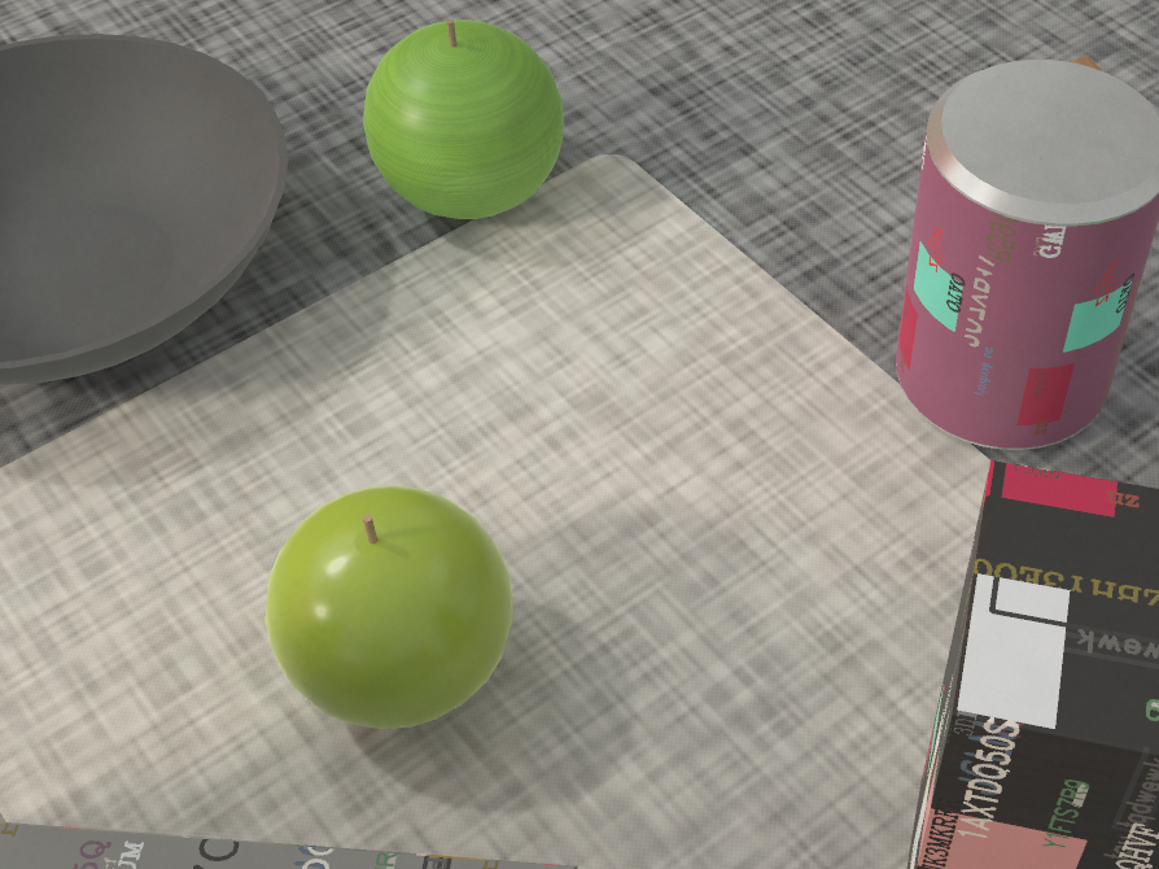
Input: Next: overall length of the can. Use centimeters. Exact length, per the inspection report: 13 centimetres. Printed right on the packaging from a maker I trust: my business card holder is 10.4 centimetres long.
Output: 13
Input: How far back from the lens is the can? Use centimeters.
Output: 49.5
